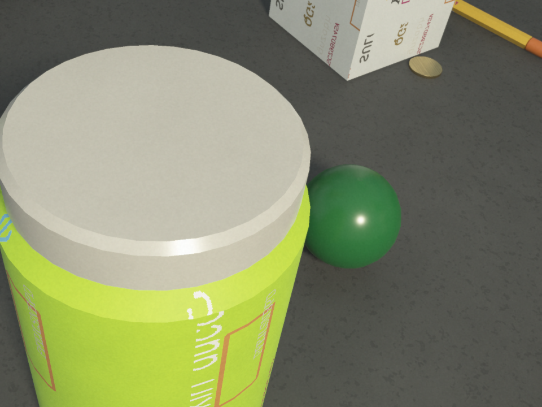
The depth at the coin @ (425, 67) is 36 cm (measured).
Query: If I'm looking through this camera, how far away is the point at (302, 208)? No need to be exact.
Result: 15 cm
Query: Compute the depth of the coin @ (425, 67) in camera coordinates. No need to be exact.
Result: 36 cm
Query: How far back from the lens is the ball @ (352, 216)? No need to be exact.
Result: 23 cm
